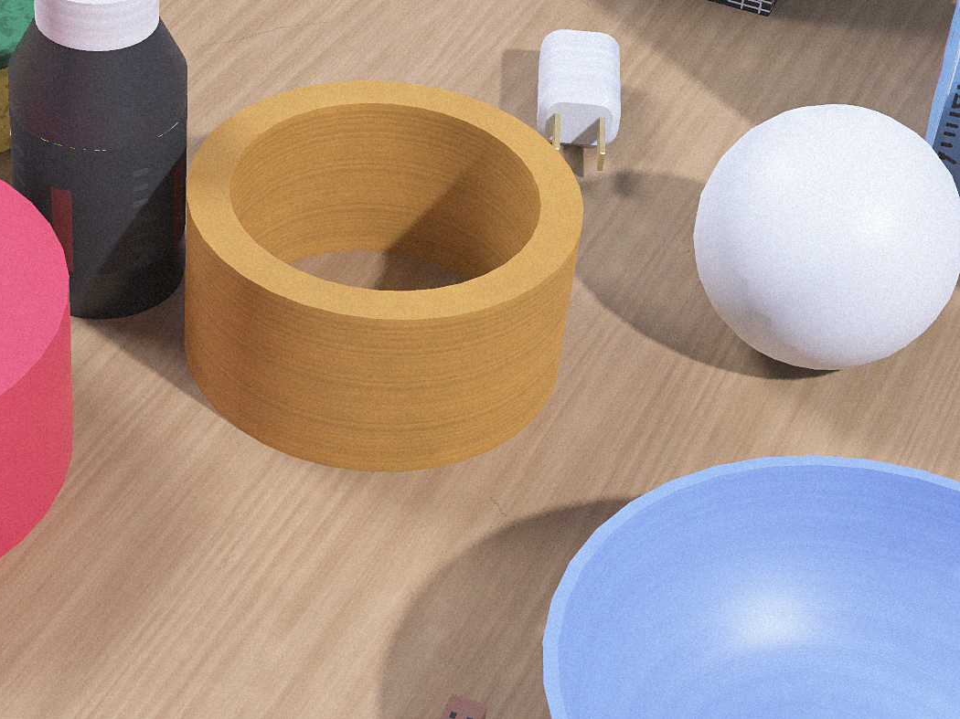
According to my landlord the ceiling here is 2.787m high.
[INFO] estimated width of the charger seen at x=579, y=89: 0.023m
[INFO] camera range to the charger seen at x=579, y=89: 0.627m
